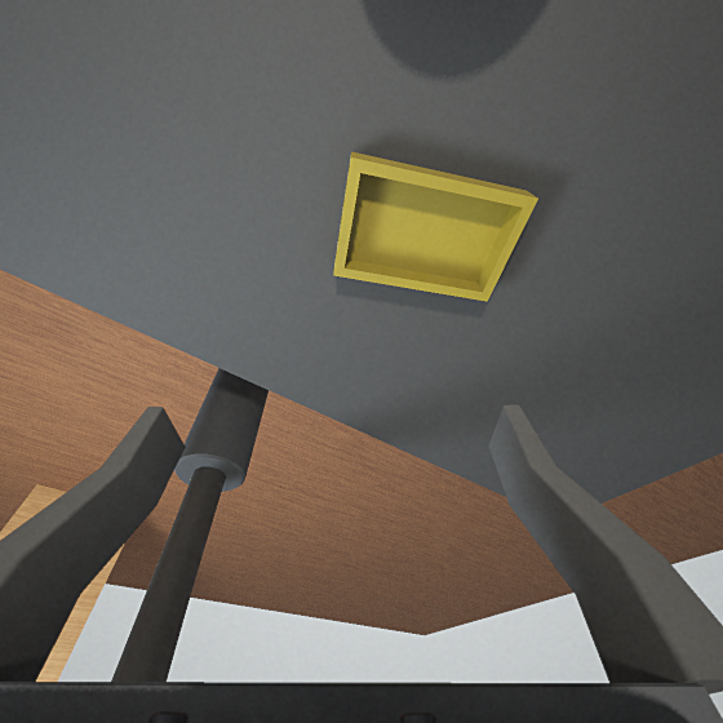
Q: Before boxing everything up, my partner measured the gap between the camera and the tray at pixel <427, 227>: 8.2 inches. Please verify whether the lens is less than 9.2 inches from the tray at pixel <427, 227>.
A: yes
